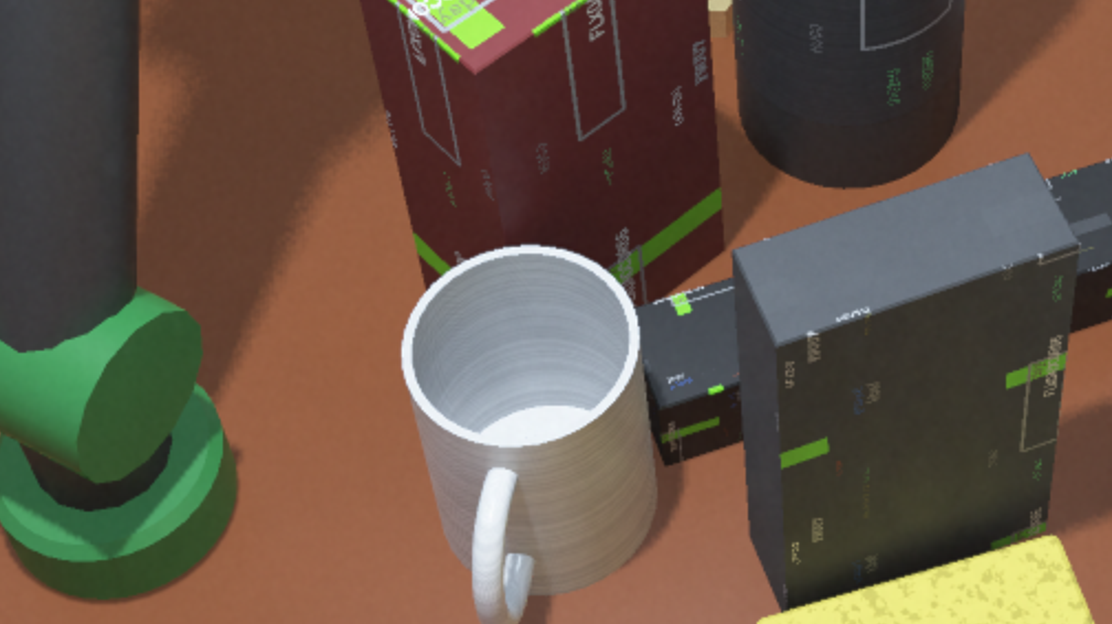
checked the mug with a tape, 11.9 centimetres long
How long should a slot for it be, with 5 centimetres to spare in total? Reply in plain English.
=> That would be 16.9 centimetres.
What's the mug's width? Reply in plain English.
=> 7.2 centimetres wide.
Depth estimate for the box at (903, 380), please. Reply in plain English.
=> It's 77.6 centimetres away.
